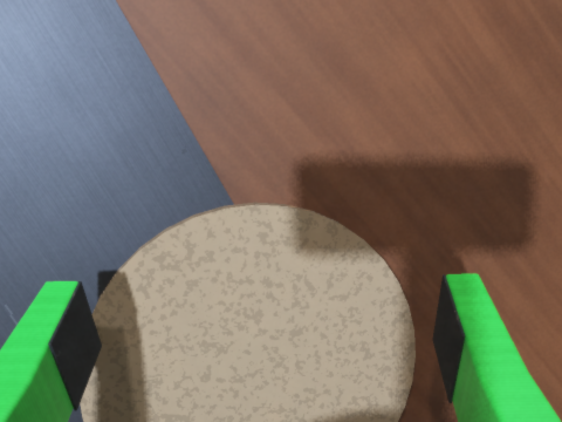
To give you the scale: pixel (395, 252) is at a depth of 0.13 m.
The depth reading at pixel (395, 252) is 0.13 m.
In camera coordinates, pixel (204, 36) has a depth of 0.114 m.
